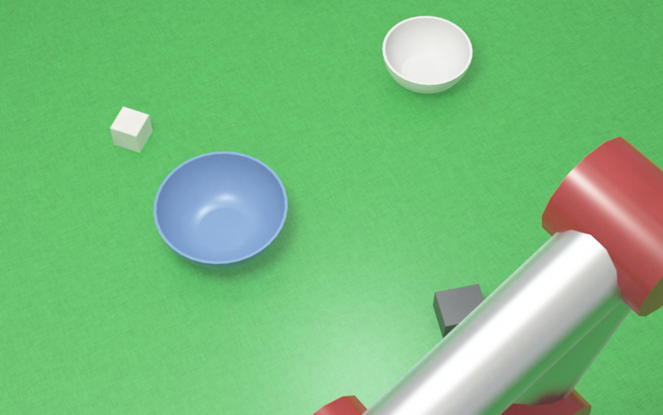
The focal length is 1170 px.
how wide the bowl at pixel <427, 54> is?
11 cm
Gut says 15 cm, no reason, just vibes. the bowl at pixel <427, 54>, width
11 cm
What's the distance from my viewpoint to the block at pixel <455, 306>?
127 cm
